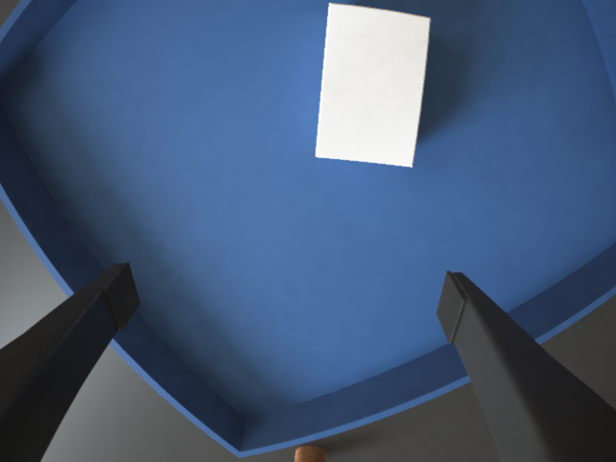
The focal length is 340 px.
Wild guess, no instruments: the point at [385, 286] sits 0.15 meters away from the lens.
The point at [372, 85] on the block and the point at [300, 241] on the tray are 0.08 meters apart.
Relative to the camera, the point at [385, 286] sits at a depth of 0.17 meters.
